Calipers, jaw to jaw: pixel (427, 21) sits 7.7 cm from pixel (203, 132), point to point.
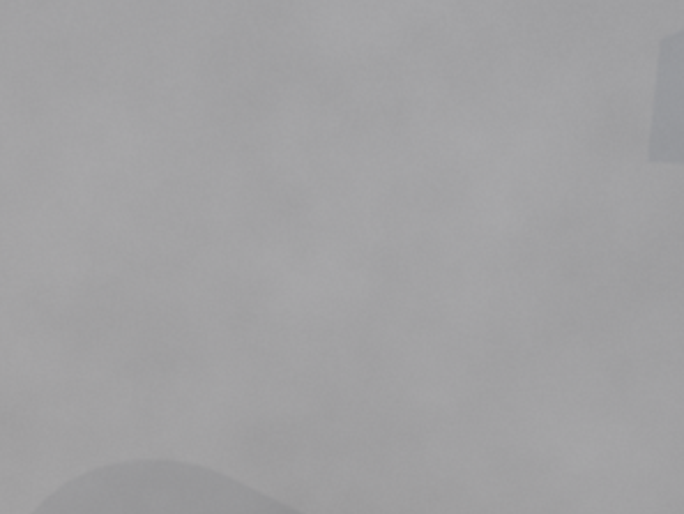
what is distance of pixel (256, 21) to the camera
40.9 cm.

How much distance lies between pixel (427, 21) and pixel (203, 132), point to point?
7.7 cm.

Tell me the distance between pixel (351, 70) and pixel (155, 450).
14.5 cm.

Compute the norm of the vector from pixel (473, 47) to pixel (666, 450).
15.3 cm.

